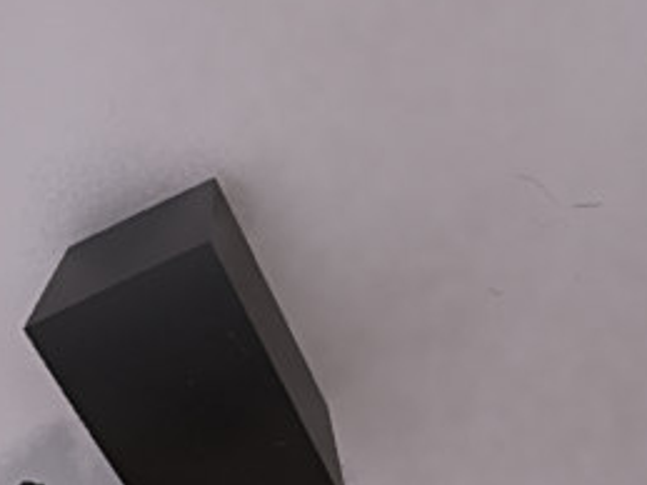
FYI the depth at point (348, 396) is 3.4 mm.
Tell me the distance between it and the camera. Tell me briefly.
3.4 mm can't be right. It looks like about 238 mm.
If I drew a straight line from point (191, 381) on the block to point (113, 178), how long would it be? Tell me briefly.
About 66 mm.
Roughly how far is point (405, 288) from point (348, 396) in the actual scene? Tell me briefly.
Around 37 mm.
